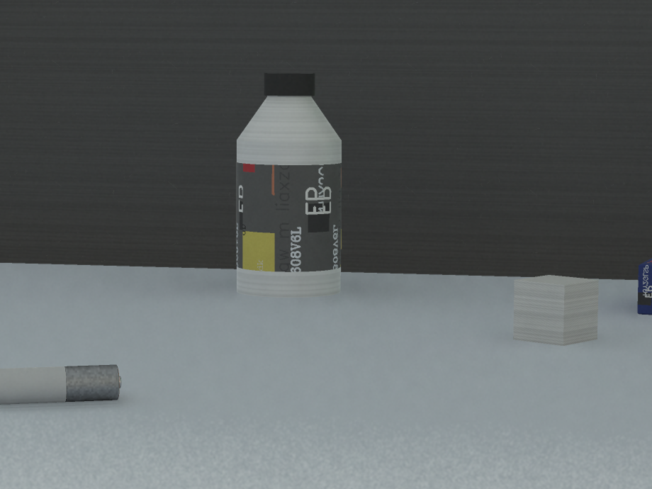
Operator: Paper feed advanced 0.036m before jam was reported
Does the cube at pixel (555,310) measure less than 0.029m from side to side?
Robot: No.
